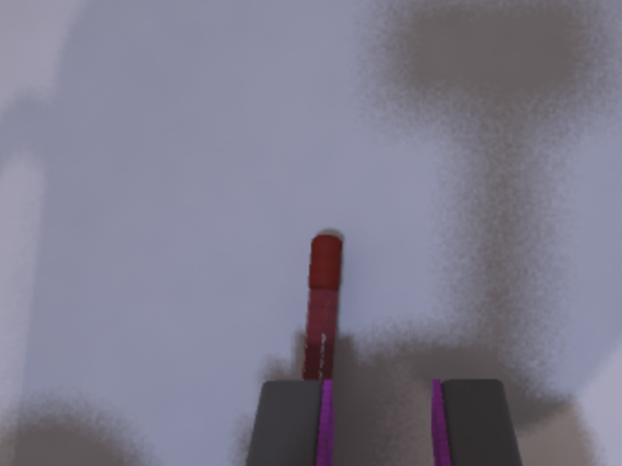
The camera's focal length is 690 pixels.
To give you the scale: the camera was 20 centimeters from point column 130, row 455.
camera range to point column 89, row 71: 24.4 centimeters.
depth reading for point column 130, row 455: 20 centimeters.
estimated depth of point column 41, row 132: 24.5 centimeters.
